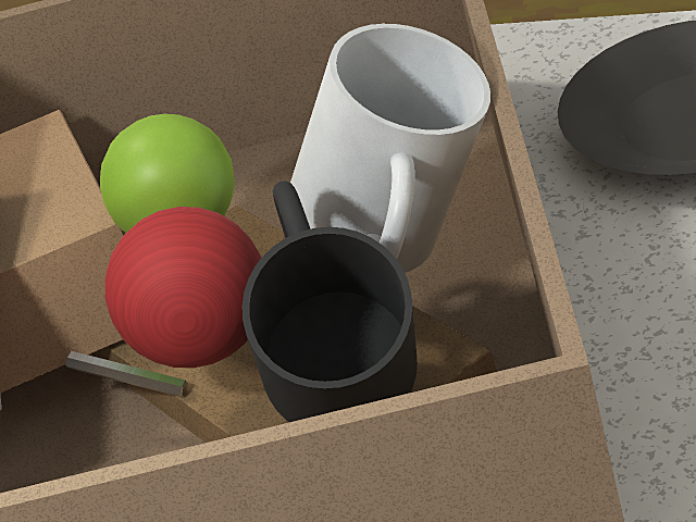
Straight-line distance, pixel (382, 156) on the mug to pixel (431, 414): 163 mm.
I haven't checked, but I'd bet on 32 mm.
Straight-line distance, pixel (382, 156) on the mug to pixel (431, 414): 163 mm.
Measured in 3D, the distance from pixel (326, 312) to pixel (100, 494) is 178 mm.
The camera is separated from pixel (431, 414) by 772 mm.
